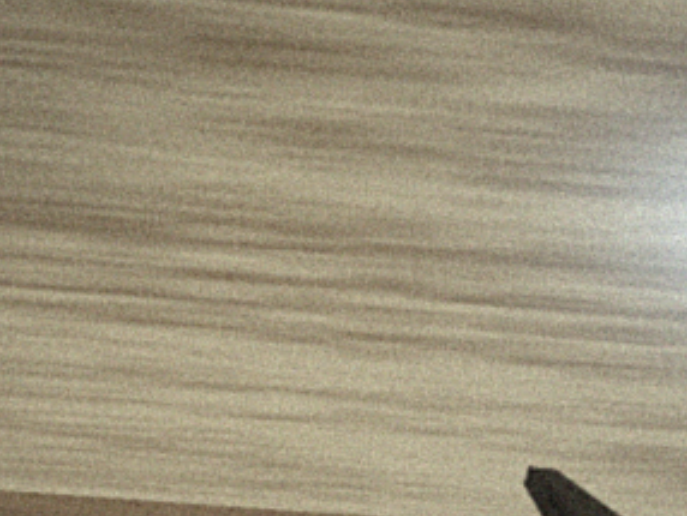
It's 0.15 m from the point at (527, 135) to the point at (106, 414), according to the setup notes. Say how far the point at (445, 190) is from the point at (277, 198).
~0.05 m
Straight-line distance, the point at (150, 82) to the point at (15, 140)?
~0.04 m
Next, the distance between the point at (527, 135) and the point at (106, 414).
0.15 m
